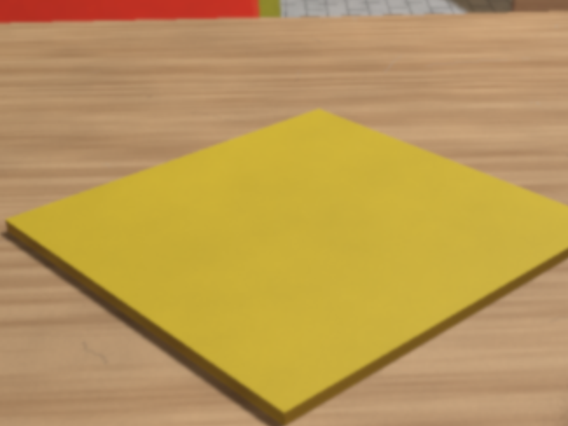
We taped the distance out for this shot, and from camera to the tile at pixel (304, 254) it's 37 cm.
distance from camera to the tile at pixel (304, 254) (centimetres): 37
